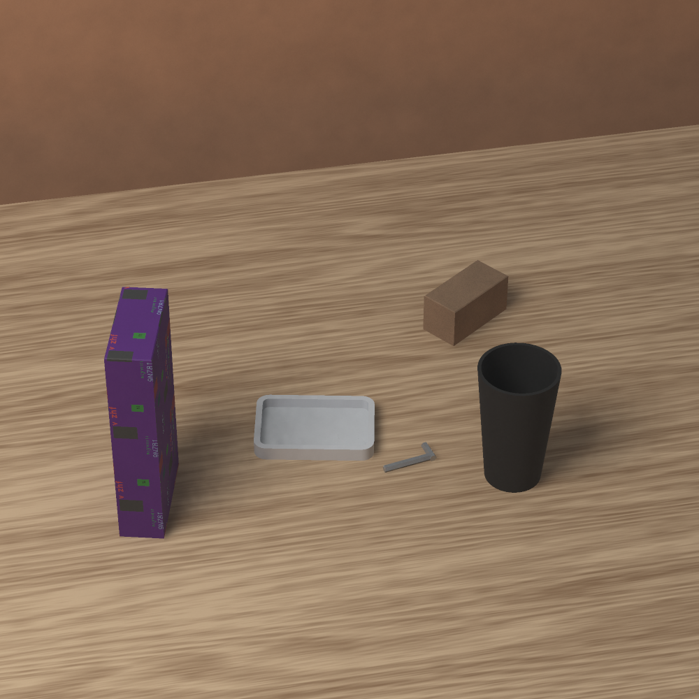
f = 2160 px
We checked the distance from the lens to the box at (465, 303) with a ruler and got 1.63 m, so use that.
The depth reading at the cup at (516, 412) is 1.46 m.
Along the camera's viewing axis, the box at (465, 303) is 1.63 m out.
